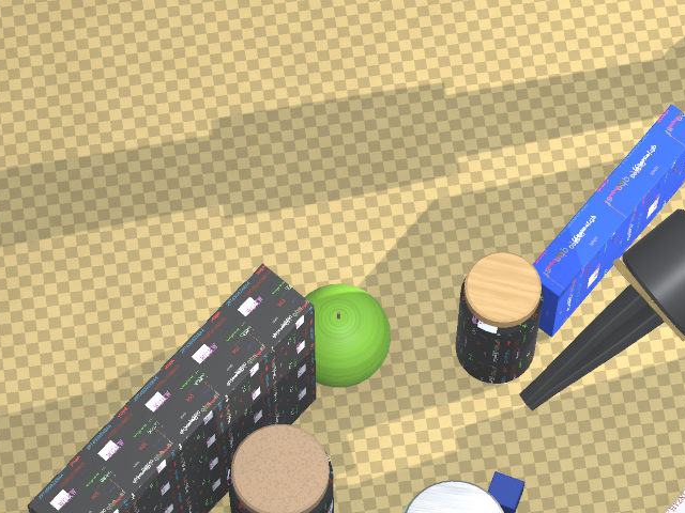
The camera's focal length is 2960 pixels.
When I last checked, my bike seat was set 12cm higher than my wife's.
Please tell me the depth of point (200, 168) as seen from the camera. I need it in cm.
It's 251cm away.
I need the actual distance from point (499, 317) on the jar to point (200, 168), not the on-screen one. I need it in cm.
About 34cm apart.
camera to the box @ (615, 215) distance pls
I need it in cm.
240cm from the camera.
